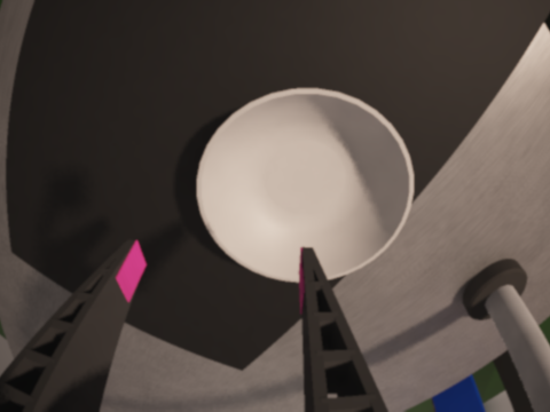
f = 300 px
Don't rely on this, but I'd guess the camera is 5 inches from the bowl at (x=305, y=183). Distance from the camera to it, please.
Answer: Around 9 inches.
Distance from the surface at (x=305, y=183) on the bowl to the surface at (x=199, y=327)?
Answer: Around 9.2 inches.
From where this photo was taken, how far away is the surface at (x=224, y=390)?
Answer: Around 17.2 inches.
